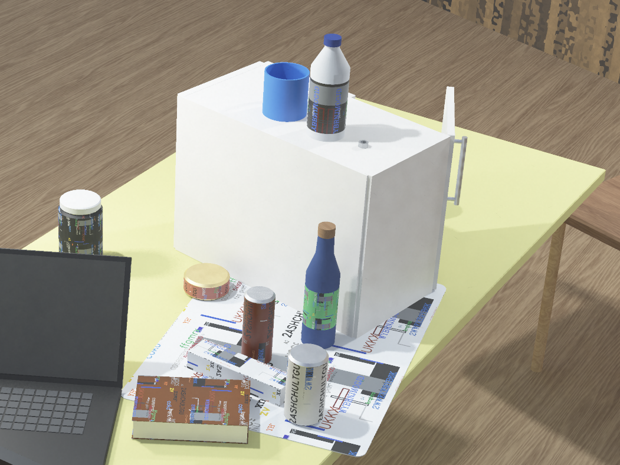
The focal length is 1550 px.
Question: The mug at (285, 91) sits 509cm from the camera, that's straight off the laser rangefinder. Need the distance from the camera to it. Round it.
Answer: 509cm

